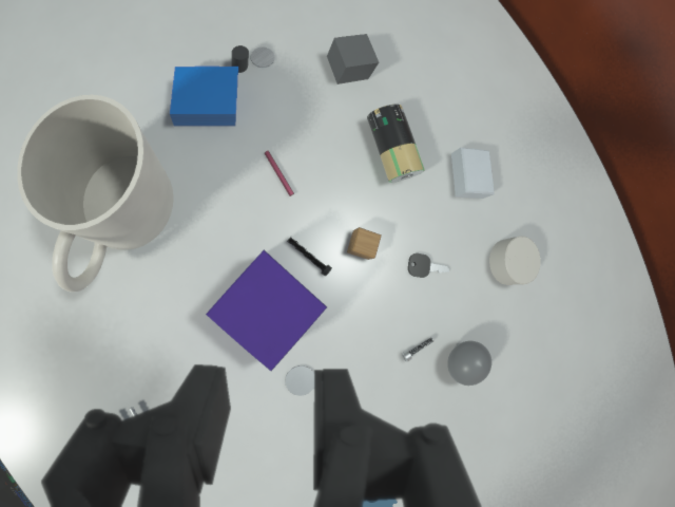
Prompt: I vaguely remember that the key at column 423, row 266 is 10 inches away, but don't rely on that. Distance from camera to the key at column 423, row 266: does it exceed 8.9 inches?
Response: Yes.

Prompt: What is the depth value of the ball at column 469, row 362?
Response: Approximately 12.6 inches.

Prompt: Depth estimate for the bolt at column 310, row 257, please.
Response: Approximately 12.8 inches.

